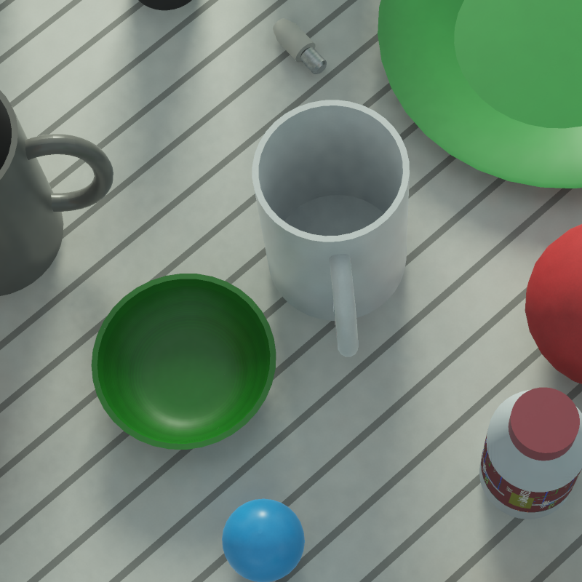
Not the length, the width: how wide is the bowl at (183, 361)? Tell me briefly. Somewhere near 3.6 inches.
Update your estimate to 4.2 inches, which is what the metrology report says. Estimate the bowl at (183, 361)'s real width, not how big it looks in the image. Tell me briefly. 4.2 inches wide.
